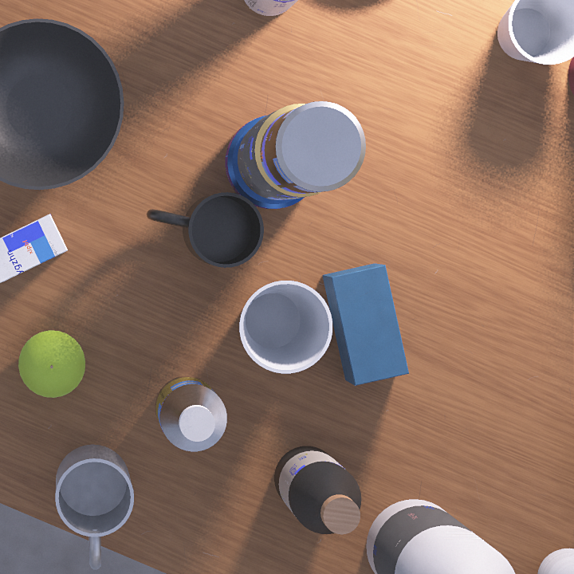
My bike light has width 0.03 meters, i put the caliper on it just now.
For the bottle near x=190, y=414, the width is 0.06 meters.
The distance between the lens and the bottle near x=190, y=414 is 1.66 meters.
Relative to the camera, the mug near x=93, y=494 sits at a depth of 1.81 meters.
